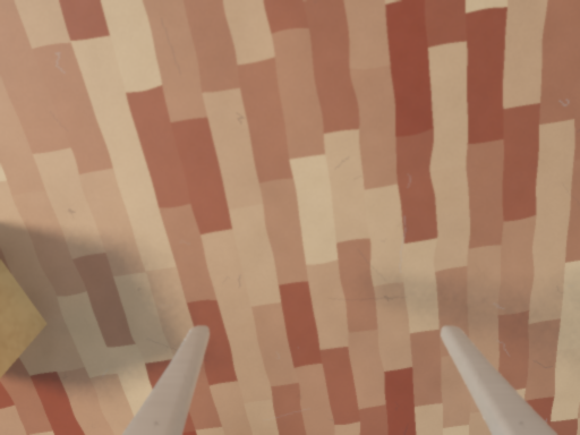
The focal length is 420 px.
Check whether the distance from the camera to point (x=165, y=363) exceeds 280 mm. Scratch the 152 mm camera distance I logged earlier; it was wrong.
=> No
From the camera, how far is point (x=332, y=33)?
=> 134 mm
